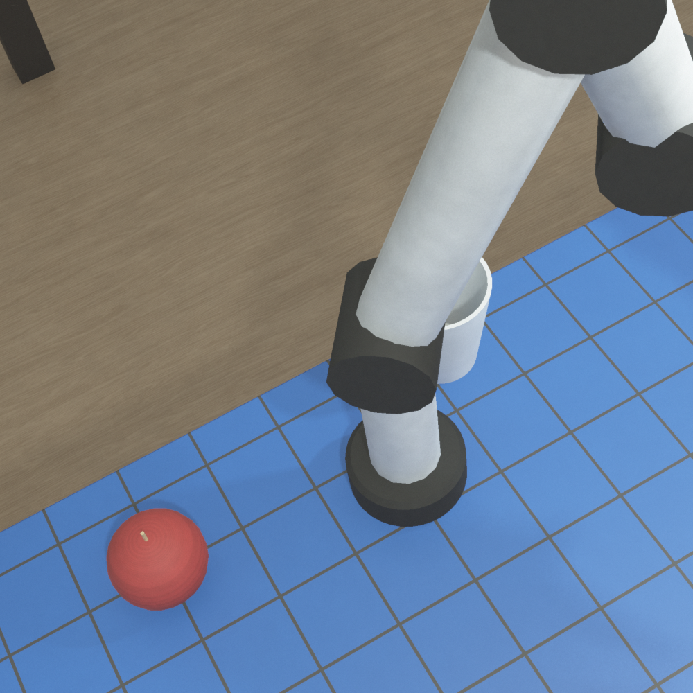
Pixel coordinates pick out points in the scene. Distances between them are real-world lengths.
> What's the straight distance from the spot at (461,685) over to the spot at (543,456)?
Roughly 17.5 cm
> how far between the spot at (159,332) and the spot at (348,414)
Roughly 105.2 cm
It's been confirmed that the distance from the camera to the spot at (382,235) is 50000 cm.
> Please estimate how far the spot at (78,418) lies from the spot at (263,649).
Roughly 108.9 cm
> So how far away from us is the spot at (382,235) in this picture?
50000 cm can't be right. It looks like about 194.3 cm.
